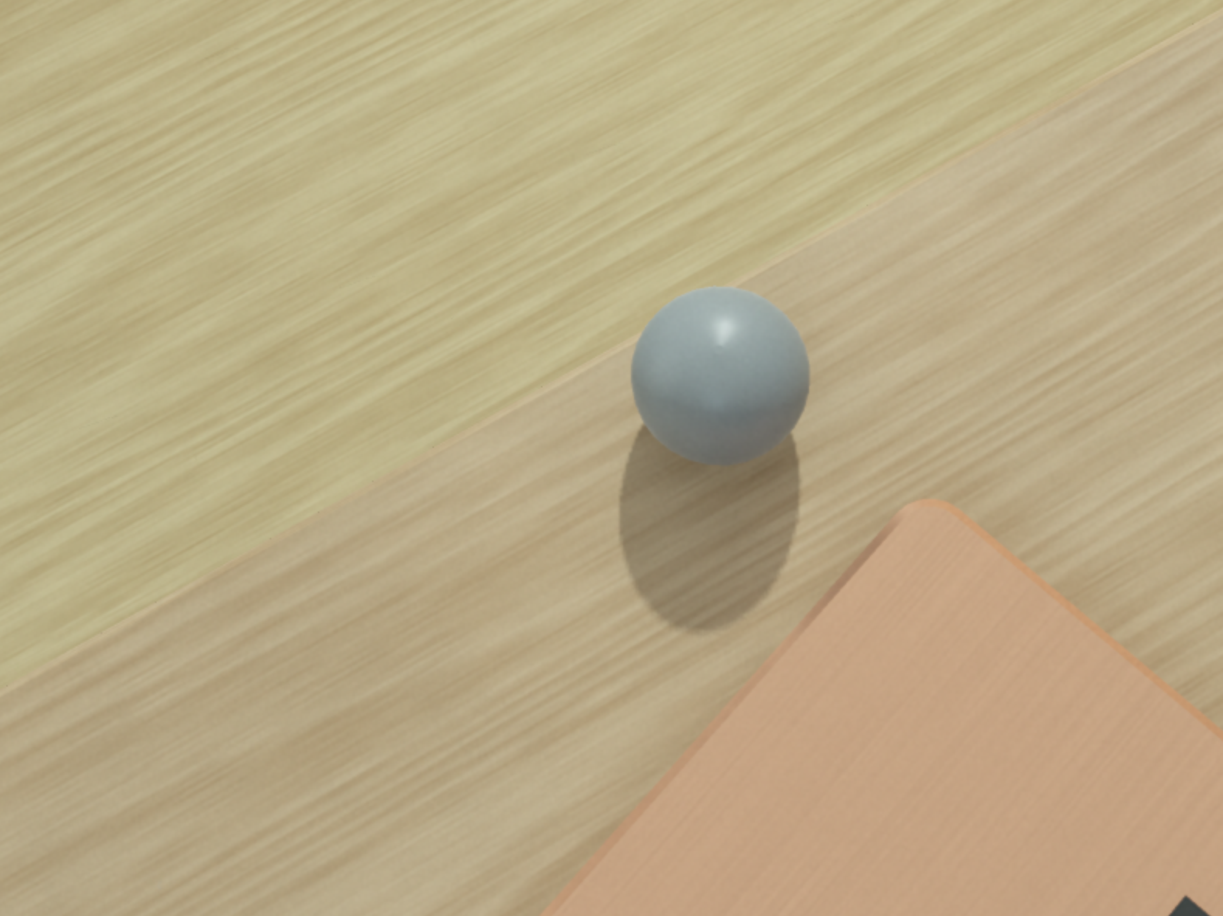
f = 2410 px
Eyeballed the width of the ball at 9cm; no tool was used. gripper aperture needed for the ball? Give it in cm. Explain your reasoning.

Depth ≈ 45.6 cm
Edges: (631, 375), (808, 375)
Span in pixels = 808 - 631 = 177 px
True span = depth · span in pixels / focal length = 45.6 · 177 / 2410 = 3.3 cm
